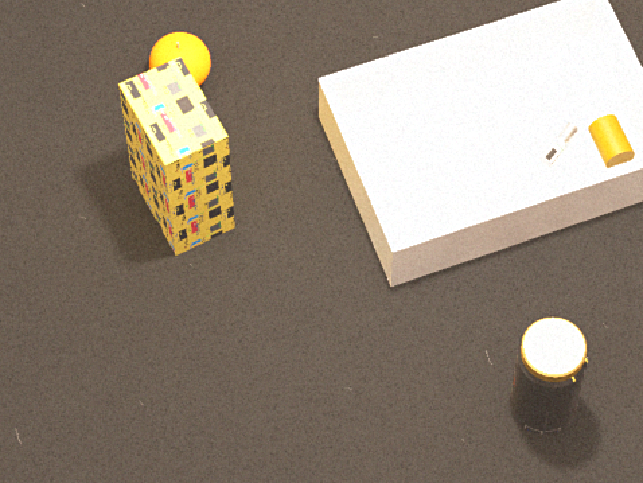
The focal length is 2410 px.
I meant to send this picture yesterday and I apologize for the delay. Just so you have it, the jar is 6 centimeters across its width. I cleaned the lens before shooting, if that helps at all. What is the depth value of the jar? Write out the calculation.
Physical span = 6.0 cm (your figure)
Edges: (515, 369), (581, 382)
Span in pixels = sqrt((581 - 515)^2 + (382 - 369)^2) = 67 px
Distance from the camera = focal length * physical span / span in pixels = 2410 * 6.0 / 67 = 215.8 cm
